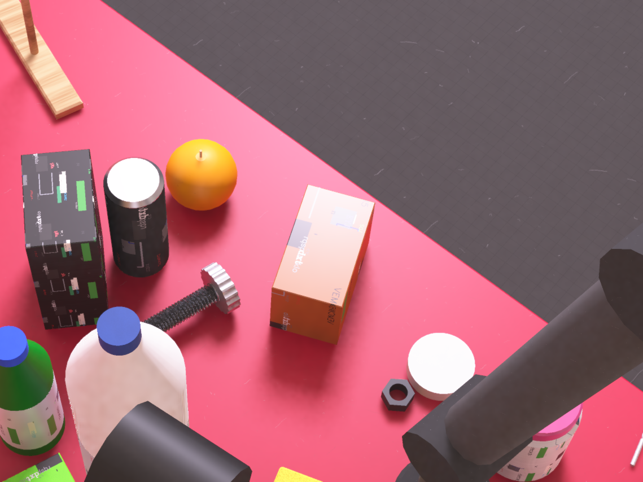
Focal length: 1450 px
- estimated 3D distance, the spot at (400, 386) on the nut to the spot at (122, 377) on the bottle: 37 cm
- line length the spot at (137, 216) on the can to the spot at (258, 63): 102.5 cm
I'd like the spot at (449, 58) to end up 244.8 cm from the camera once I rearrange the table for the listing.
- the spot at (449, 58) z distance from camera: 228.6 cm
